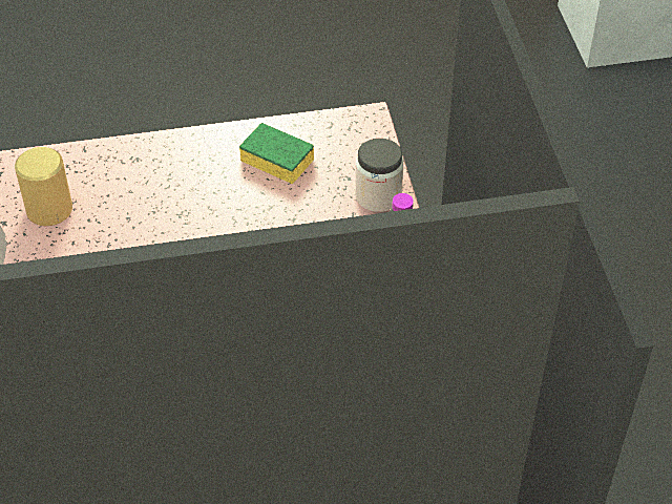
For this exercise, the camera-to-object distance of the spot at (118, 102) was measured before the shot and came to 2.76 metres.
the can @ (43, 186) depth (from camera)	1.67 metres.
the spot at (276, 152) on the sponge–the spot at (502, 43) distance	0.35 metres.
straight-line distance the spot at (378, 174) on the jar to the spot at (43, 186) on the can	0.43 metres.
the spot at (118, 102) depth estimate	2.76 metres.
